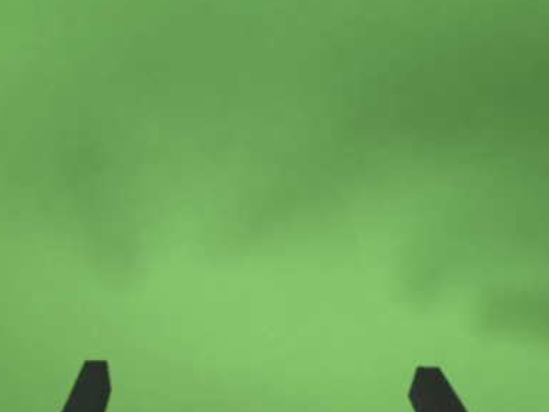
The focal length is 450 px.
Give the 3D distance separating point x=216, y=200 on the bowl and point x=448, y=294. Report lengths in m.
0.063 m
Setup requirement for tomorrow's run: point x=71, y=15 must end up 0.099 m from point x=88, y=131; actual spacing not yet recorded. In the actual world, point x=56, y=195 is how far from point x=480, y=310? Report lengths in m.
0.107 m
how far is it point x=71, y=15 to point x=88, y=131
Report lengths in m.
0.029 m
